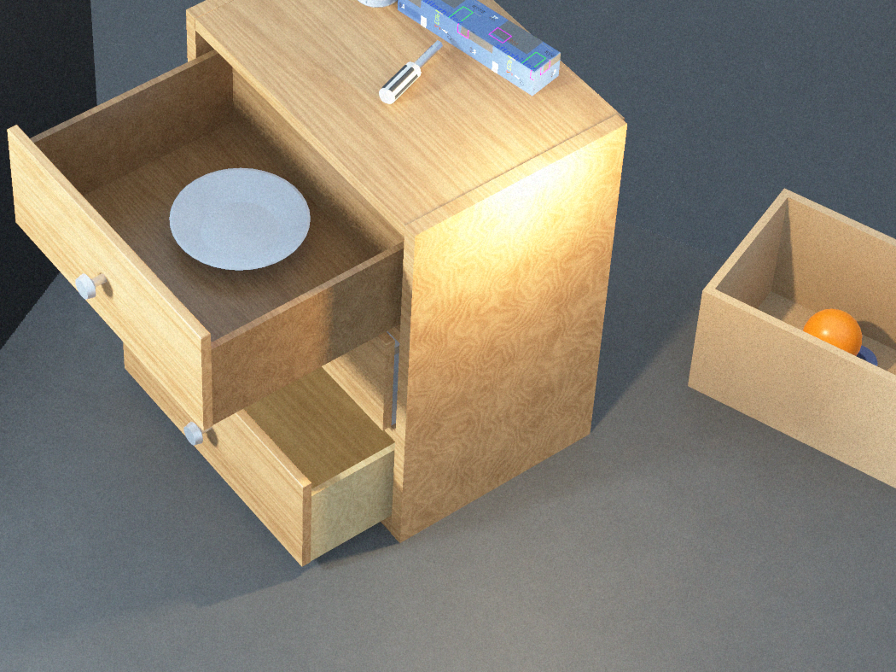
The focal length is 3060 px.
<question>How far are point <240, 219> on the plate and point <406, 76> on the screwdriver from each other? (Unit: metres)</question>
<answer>Approximately 0.26 meters</answer>
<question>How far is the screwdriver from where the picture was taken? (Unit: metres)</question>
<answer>Approximately 3.25 meters</answer>
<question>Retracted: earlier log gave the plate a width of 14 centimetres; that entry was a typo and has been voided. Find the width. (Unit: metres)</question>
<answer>Approximately 0.15 meters</answer>
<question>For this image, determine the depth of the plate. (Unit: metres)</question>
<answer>Approximately 3.36 meters</answer>
